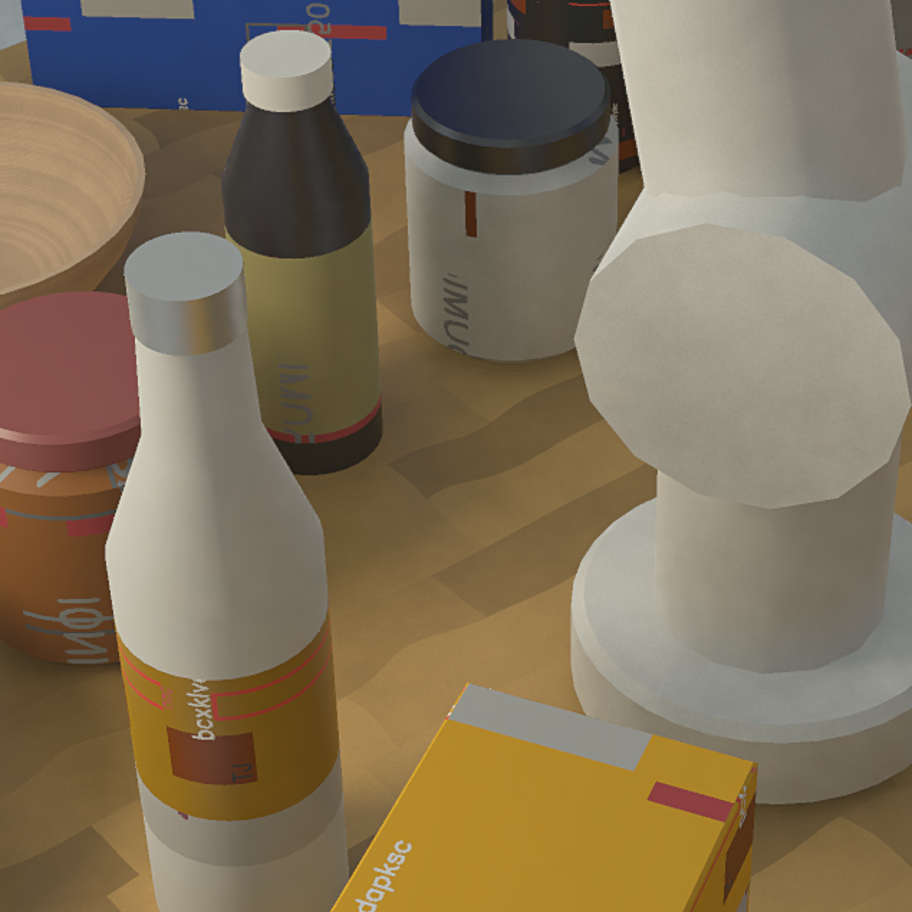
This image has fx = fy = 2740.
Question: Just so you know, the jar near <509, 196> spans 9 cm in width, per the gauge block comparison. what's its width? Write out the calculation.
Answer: Real size ≈ 9.0 cm (from the question)
Answer: 9.0 cm
